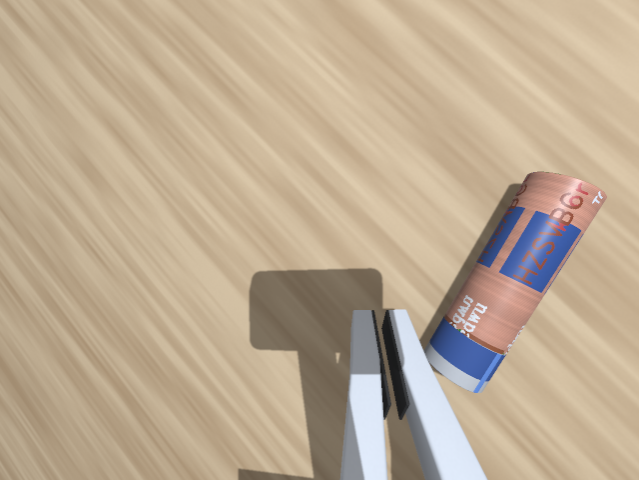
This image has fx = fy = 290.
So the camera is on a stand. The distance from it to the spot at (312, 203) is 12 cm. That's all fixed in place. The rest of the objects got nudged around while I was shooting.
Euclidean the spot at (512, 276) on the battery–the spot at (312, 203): 7.5 cm
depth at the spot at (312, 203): 12 cm
